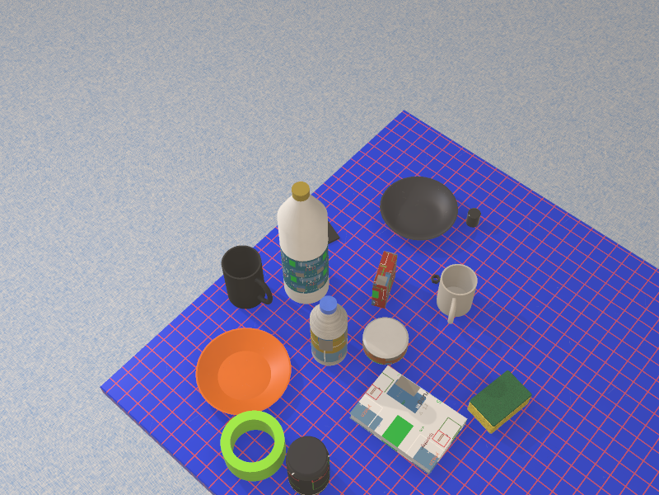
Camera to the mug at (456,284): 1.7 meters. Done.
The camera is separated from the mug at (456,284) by 1.7 meters.
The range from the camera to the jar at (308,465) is 1.4 meters.
